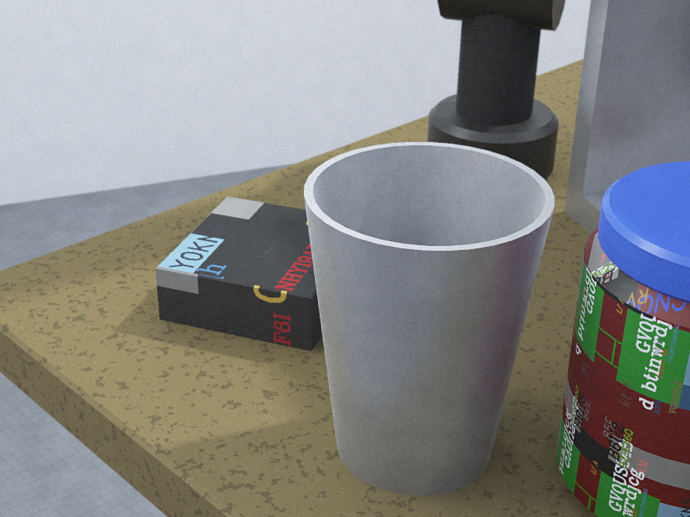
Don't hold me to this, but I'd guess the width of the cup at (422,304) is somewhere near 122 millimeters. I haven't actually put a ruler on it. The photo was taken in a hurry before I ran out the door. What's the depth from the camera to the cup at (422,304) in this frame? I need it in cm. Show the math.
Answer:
Real size: about 7.1 cm
Edges: (316, 290), (519, 342)
Size in the image = sqrt((519 - 316)^2 + (342 - 290)^2) = 210 px
Focal length: about 1150 px
Distance from the camera = focal length * real size / size in the image = 1150 * 7.1 / 210 = 38.9 cm
